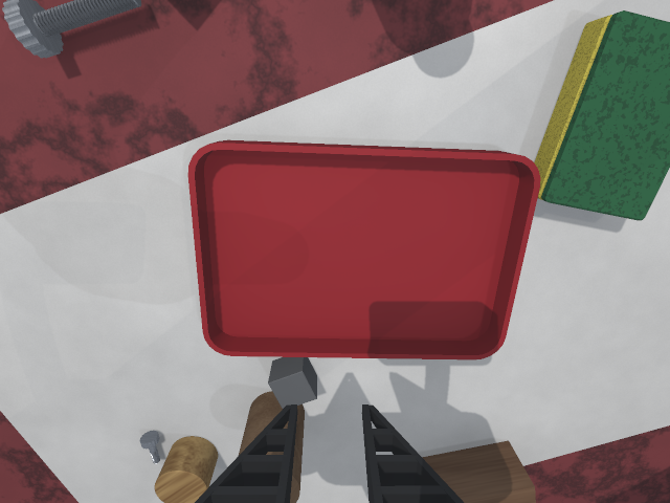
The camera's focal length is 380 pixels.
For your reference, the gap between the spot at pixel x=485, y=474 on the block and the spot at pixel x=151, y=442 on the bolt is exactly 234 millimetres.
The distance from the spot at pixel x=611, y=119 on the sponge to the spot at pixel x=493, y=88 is 57 millimetres.
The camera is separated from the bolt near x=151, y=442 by 261 millimetres.
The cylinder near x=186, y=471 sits 248 millimetres from the camera.
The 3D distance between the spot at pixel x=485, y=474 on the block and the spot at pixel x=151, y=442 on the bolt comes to 234 millimetres.
